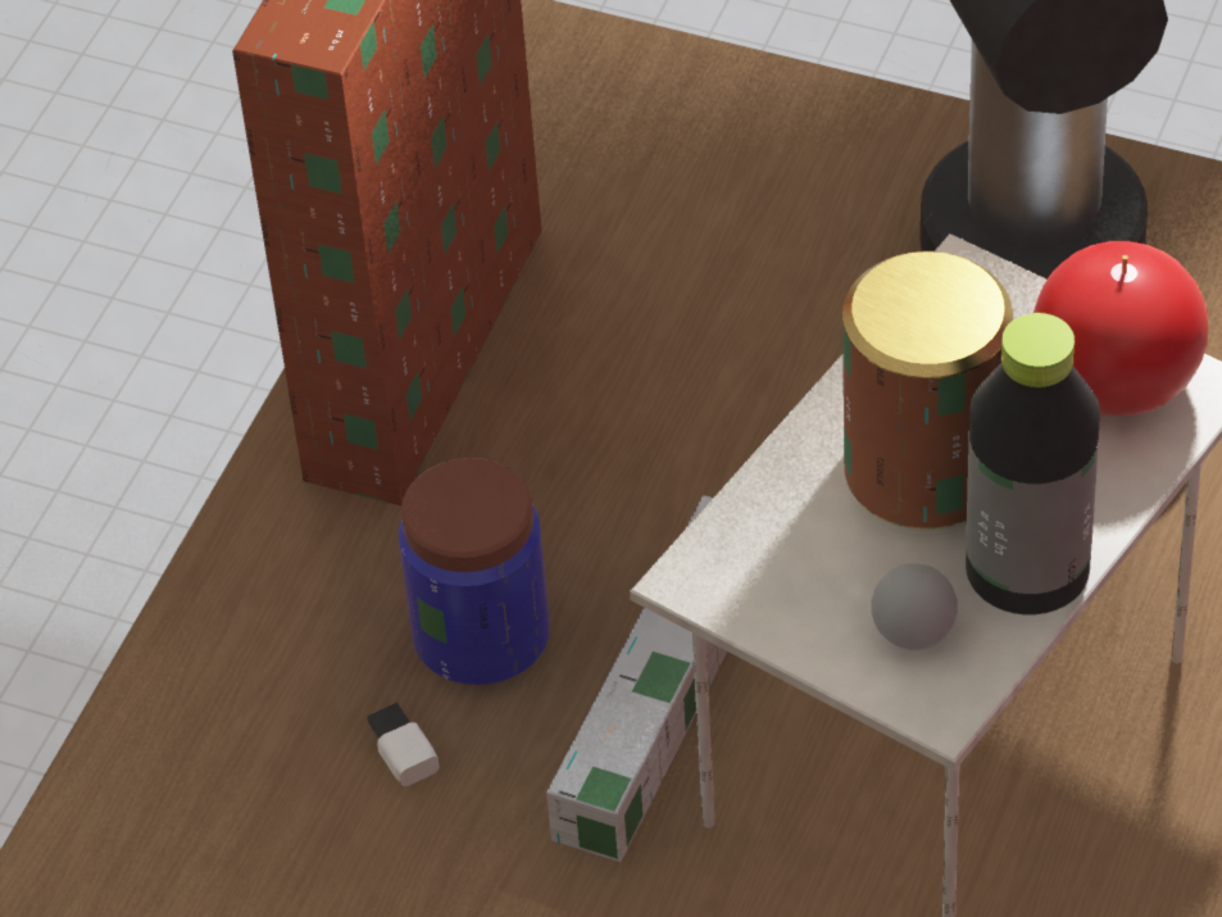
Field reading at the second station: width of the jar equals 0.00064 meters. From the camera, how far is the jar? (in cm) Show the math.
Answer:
0.00064 meters can't be right, so I'll go by the picture.
Real span ≈ 6.7 cm
Edges: (405, 579), (542, 562)
Apparent span = √((542 - 405)² + (579 - 562)²) = 138 px
Focal length ≈ 4080 px
Distance = focal length · real span / apparent span = 4080 · 6.7 / 138 = 198.1 cm
